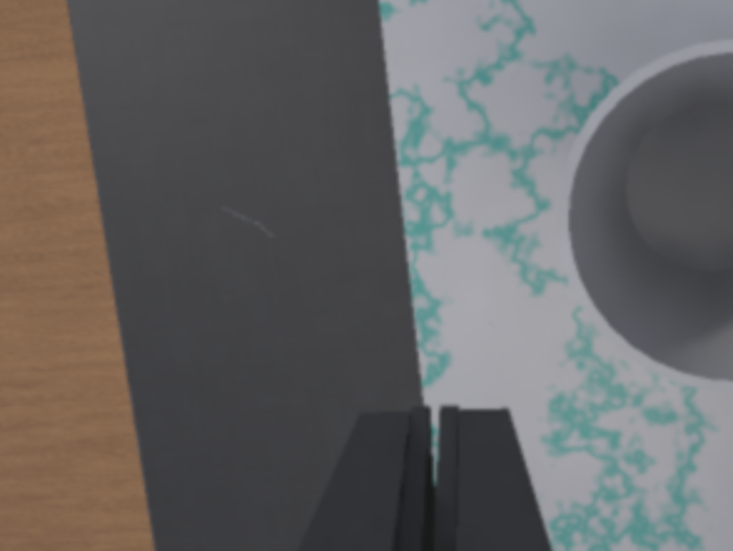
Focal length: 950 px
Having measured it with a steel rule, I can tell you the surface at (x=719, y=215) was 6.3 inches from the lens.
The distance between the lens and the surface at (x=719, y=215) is 6.3 inches.
